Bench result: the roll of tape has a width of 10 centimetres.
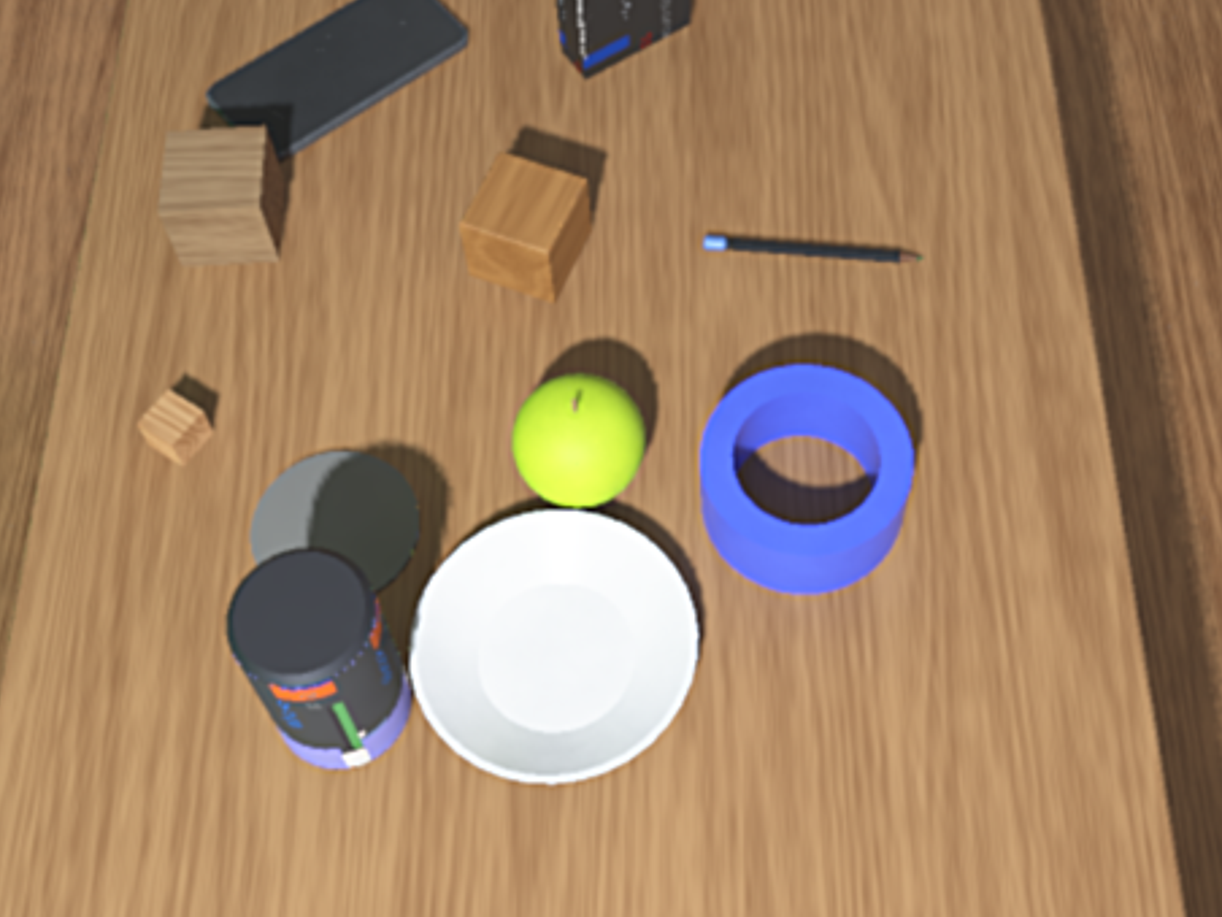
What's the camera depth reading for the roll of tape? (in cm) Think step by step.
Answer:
True size ≈ 10.0 cm (as stated)
Endpoints: (701, 480), (909, 480)
Apparent size = 909 - 701 = 208 px
Focal length ≈ 1830 px
Distance from the camera = focal length × true size / apparent size = 1830 × 10.0 / 208 = 88.0 cm
